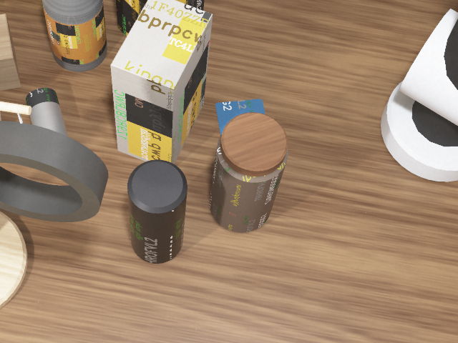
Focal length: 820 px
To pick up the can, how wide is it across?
roughly 2 in
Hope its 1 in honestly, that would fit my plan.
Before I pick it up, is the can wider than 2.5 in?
nope
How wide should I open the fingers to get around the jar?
roughly 2.5 in
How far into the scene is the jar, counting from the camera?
roughly 28.5 in
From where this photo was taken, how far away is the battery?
roughly 33.8 in
